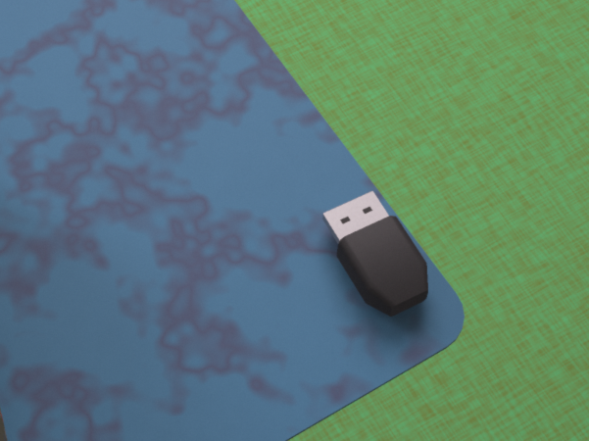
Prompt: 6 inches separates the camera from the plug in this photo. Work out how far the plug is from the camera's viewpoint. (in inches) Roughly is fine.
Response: 6 inches

